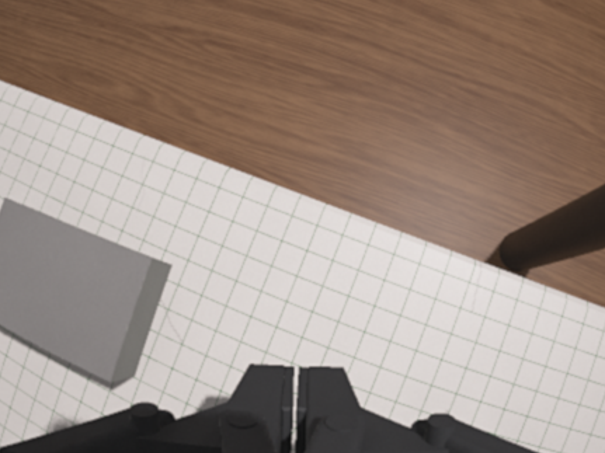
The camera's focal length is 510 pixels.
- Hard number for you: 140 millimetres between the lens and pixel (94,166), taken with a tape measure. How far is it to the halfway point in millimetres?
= 70
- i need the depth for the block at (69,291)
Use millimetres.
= 117
